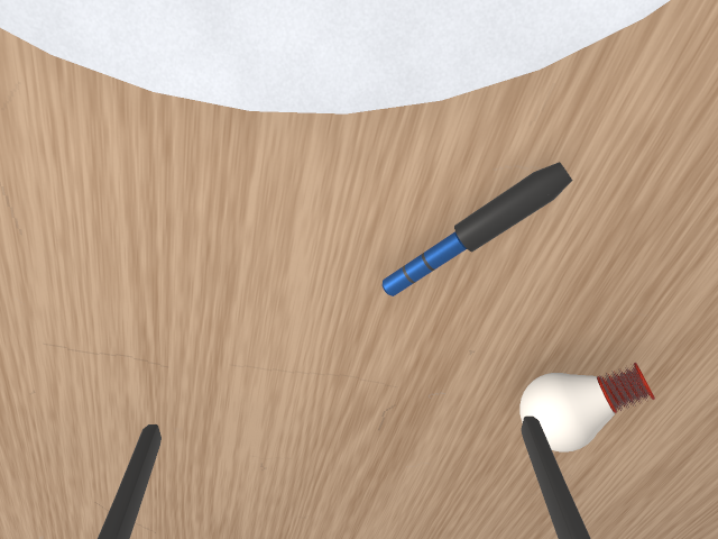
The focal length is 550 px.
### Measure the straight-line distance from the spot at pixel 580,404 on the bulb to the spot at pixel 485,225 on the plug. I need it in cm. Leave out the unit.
7.6

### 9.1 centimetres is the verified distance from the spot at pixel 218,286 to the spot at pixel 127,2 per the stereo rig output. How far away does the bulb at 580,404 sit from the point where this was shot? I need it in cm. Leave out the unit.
18.6

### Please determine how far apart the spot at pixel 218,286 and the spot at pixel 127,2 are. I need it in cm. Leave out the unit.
9.1

